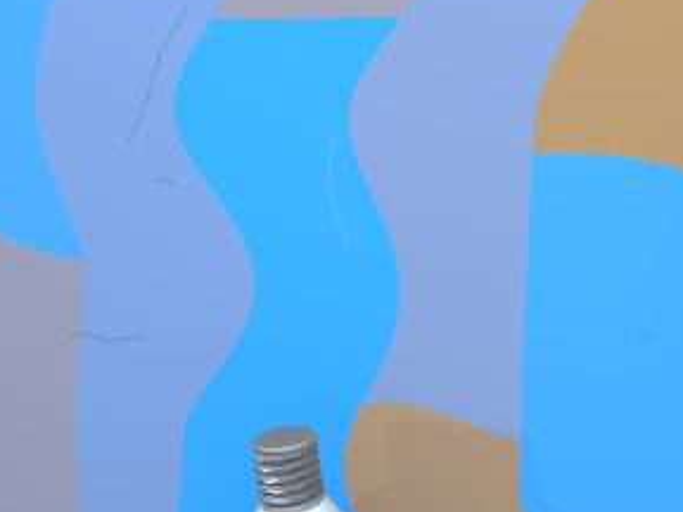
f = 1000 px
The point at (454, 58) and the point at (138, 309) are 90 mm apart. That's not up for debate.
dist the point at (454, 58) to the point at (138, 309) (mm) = 90
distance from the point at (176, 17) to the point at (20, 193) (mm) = 55
